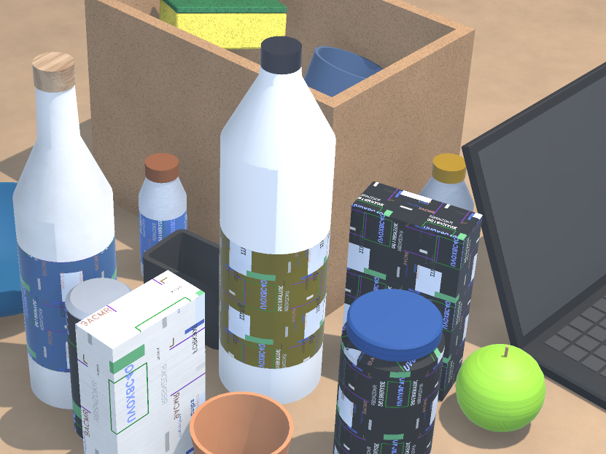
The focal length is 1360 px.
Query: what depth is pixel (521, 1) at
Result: 179.4 centimetres
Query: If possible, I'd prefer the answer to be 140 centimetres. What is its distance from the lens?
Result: 179.4 centimetres
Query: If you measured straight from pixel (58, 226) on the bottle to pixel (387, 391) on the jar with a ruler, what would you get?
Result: 27.2 centimetres
